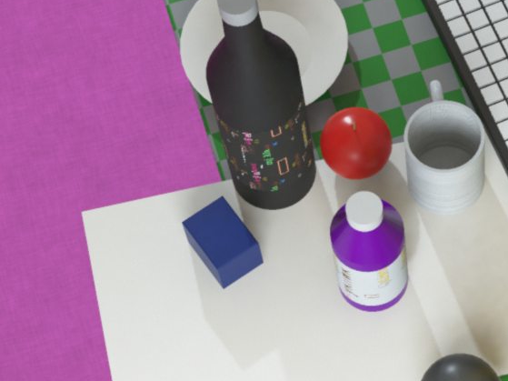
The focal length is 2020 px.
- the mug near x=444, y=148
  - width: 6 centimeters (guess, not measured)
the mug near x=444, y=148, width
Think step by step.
Distance ≈ 177.3 cm
Edges: (404, 147), (483, 147)
Size in pixels = 483 − 404 = 79 px
True size = distance × size in pixels ÷ focal length = 177.3 × 79 ÷ 2020 = 6.9 cm
